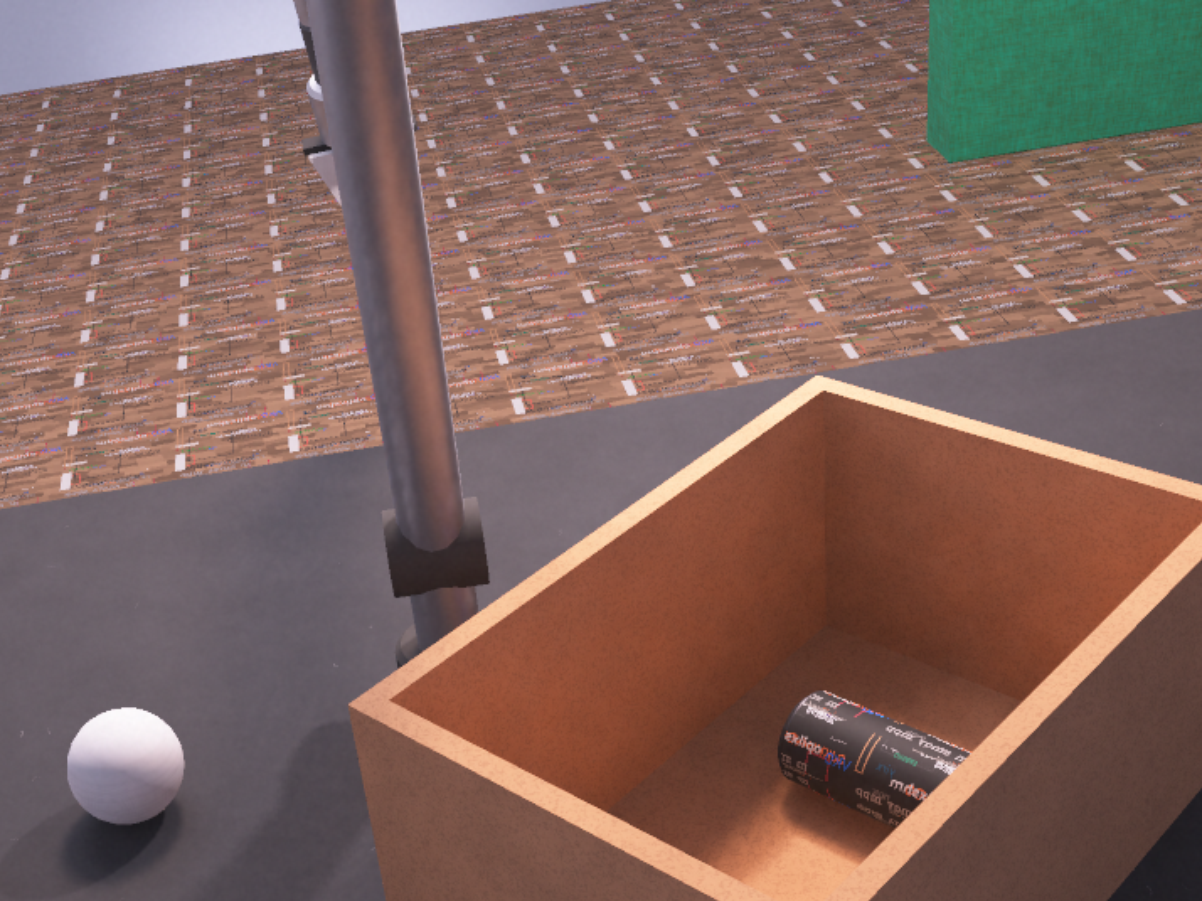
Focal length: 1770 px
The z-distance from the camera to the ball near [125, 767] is 994 millimeters.
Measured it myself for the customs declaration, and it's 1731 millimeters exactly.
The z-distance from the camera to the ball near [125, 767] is 1731 millimeters.
